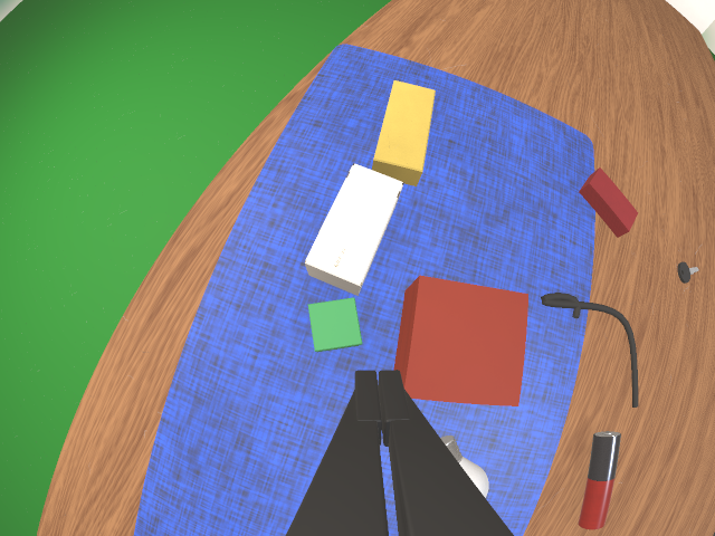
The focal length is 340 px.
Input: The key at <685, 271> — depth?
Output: 21.1 cm
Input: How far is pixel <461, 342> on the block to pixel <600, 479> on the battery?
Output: 15.3 cm
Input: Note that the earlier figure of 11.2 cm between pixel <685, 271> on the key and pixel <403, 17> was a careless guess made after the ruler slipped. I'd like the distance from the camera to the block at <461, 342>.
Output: 15.3 cm
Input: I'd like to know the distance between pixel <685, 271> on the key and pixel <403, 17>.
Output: 36.8 cm
